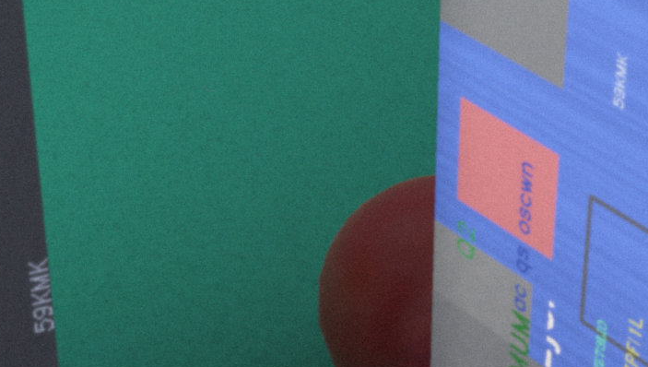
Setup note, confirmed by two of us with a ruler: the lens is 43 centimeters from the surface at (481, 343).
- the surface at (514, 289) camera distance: 41 centimeters
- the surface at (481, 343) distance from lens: 43 centimeters
